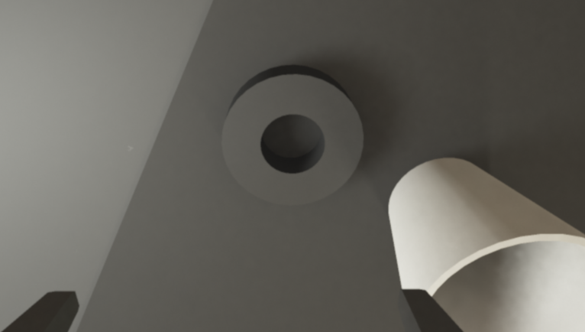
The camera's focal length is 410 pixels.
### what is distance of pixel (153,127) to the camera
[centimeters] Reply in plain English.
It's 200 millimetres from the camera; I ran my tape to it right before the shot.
Along the camera's viewing axis, pixel (153,127) is 20 cm out.

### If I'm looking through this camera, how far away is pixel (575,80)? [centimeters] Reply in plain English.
Pixel (575,80) sits 19.6 cm from the camera.

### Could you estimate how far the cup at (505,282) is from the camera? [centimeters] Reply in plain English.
The depth of the cup at (505,282) is 19.8 cm.

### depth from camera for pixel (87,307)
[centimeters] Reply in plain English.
The camera sees pixel (87,307) at a depth of 24.9 cm.

